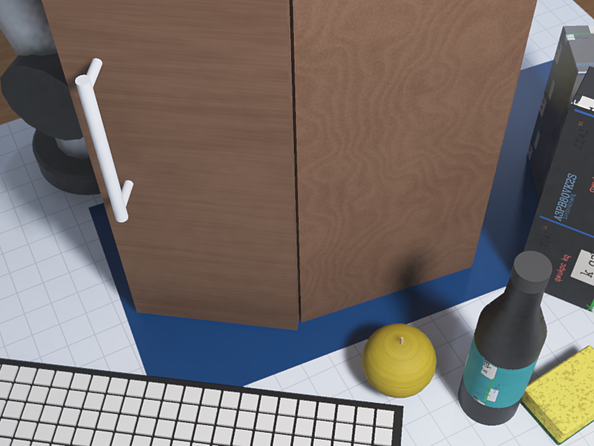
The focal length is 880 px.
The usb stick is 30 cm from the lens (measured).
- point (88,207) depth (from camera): 103.9 cm
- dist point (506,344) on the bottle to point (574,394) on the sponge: 14.7 cm
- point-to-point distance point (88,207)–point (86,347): 18.9 cm
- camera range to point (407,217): 85.5 cm
